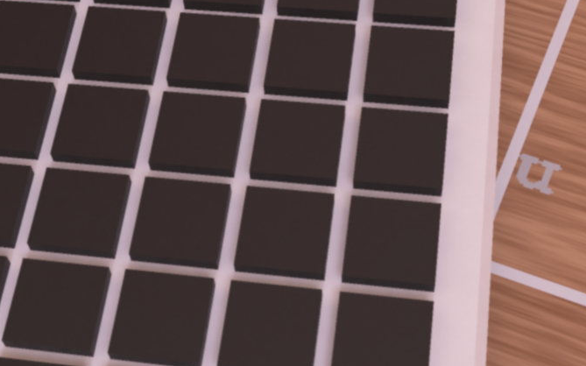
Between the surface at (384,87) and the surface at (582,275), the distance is 51 millimeters.
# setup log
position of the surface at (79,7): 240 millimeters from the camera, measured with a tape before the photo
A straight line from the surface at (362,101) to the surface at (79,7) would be 61 millimeters long.
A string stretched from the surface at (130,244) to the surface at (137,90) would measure 33 millimeters.
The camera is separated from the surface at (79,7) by 240 millimeters.
